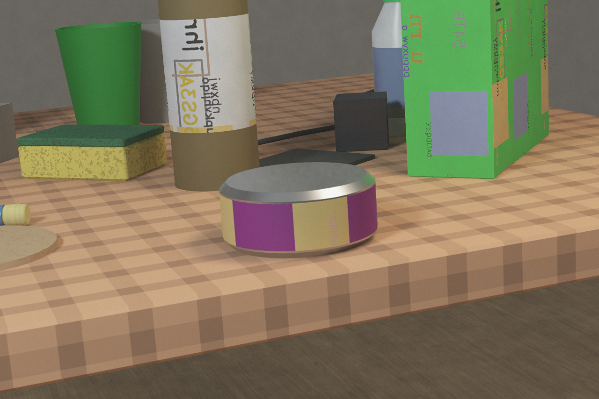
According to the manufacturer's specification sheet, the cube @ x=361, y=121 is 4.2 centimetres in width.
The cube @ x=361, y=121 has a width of 4.2 centimetres.
